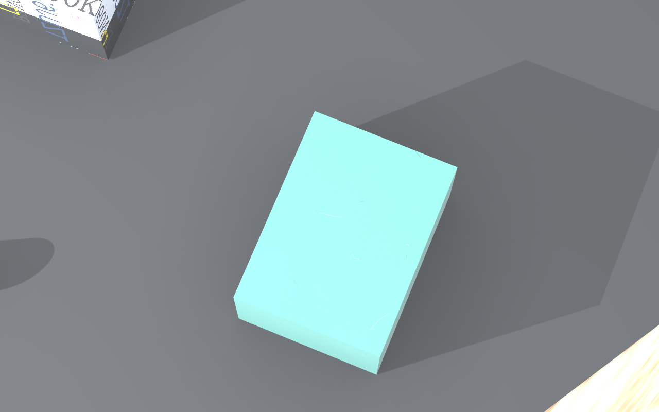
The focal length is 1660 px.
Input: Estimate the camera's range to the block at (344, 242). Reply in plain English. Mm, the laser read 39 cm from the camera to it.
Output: The range from the camera to the block at (344, 242) is 39 cm.
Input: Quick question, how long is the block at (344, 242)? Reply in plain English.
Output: The true length of the block at (344, 242), not its pixel size, is 5.4 cm.
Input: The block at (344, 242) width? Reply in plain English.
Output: The block at (344, 242) has a width of 3.8 cm.
